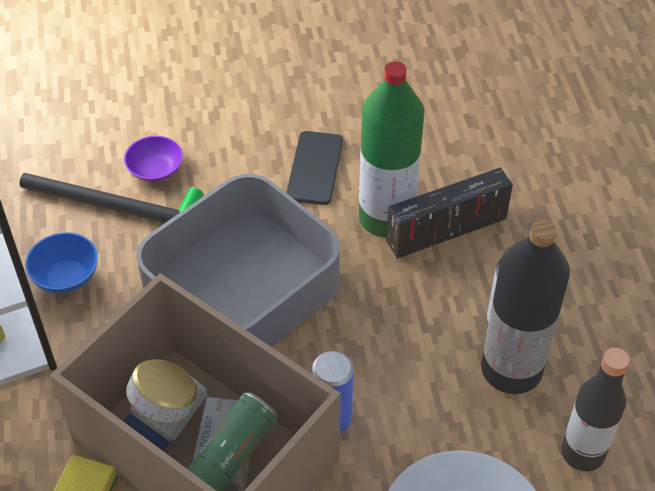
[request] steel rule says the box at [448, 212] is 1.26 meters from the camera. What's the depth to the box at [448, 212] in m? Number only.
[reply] 1.26
